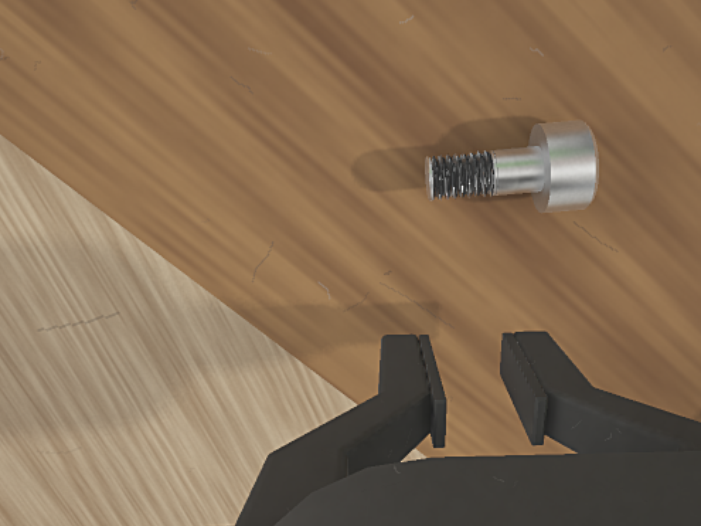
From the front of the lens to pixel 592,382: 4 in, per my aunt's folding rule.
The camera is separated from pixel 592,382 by 4 in.
